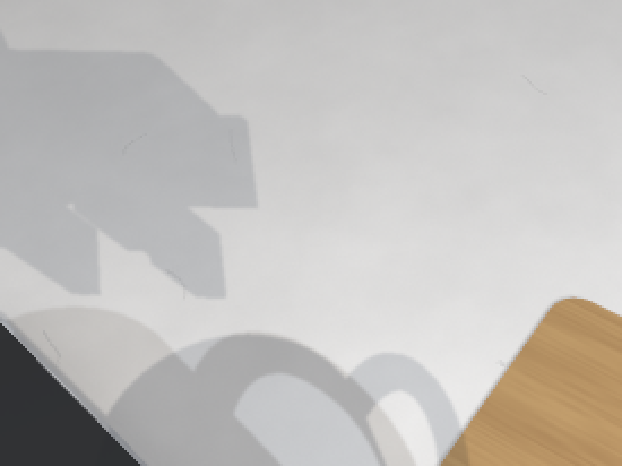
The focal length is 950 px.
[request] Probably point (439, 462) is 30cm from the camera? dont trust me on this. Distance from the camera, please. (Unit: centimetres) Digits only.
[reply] 33.5
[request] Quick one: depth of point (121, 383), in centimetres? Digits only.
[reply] 37.3
